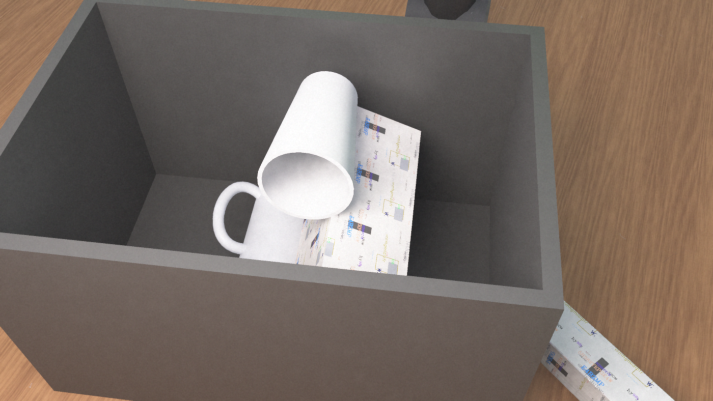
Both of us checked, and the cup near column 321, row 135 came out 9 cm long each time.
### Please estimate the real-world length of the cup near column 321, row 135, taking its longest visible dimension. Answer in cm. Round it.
9

